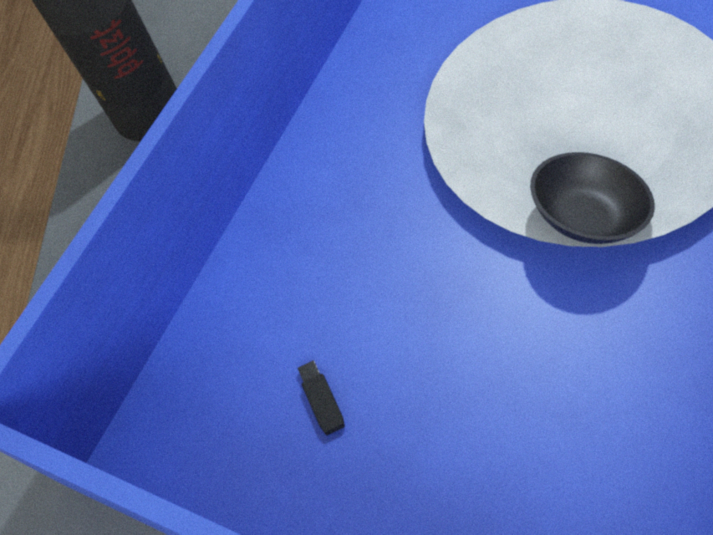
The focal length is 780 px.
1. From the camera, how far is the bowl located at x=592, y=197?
52.5 centimetres
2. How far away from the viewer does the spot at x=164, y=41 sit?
69.5 centimetres
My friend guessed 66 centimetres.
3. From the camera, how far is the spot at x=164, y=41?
69.5 centimetres
